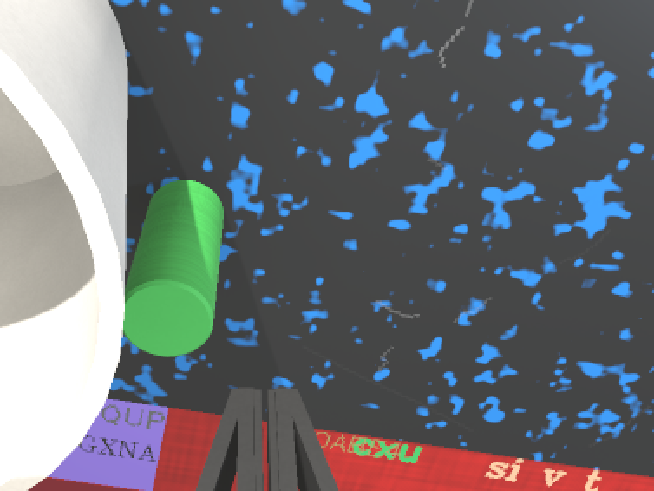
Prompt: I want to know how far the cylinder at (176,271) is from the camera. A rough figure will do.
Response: 14 cm

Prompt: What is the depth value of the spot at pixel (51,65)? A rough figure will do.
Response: 8 cm

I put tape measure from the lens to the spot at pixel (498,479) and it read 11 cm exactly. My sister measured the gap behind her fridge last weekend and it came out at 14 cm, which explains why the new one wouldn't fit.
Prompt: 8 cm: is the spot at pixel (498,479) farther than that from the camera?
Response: yes

